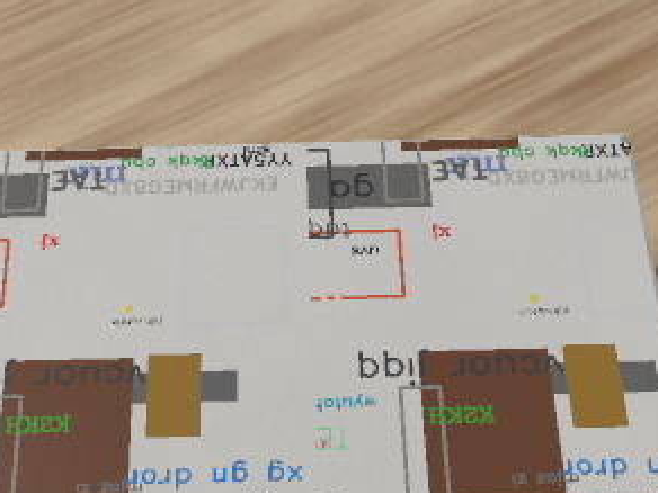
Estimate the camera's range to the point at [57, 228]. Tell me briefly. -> 18.1 centimetres or so.
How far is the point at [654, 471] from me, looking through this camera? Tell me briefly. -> Maybe 16.2 centimetres.
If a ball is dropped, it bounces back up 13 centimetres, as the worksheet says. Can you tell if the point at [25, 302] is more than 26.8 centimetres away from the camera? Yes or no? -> No.
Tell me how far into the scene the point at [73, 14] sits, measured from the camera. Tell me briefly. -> I'd estimate 24.7 centimetres.
